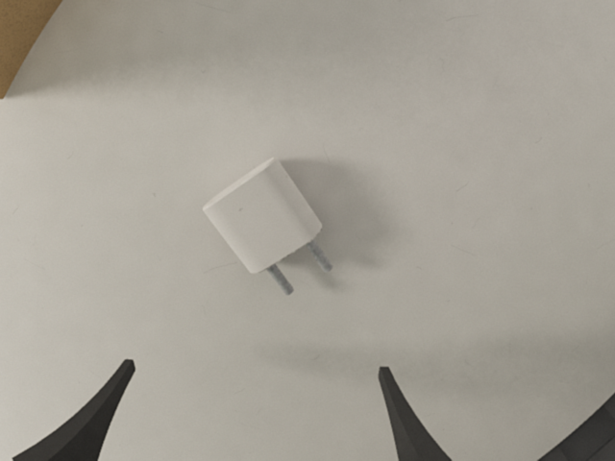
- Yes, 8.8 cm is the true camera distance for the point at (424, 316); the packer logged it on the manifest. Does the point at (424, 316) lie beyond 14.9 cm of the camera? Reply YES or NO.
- NO.
